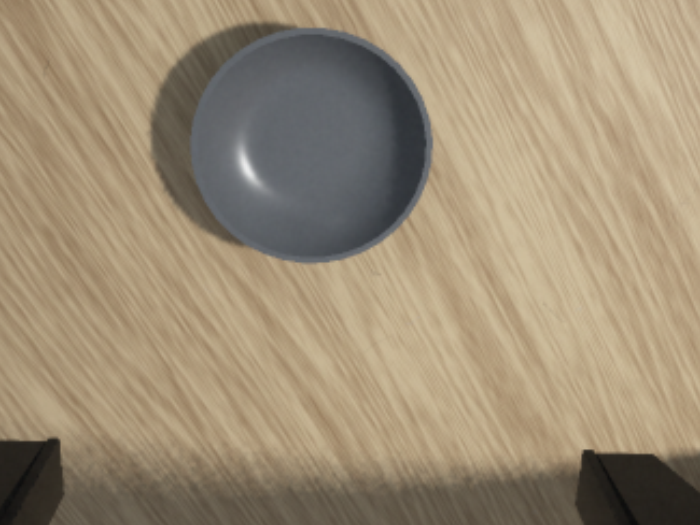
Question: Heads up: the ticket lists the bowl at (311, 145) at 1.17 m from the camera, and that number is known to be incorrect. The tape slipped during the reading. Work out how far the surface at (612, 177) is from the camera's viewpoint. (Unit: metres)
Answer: 0.42 m

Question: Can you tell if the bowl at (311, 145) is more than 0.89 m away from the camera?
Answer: no

